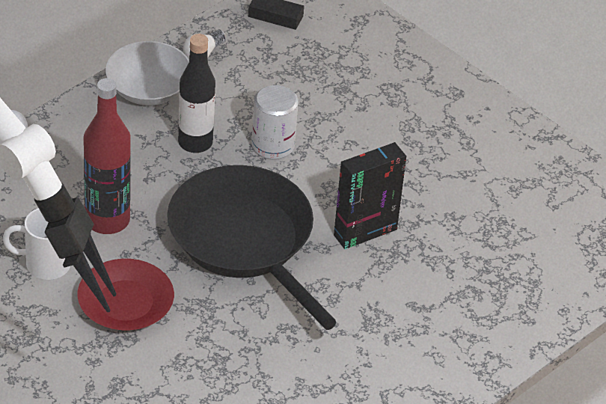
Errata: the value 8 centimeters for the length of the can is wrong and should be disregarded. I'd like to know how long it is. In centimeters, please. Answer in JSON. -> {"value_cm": 12}
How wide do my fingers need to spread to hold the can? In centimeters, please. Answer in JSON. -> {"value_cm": 7}
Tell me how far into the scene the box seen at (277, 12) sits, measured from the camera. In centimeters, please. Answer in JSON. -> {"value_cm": 422}
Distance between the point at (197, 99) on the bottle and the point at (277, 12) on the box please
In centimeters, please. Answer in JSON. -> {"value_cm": 38}
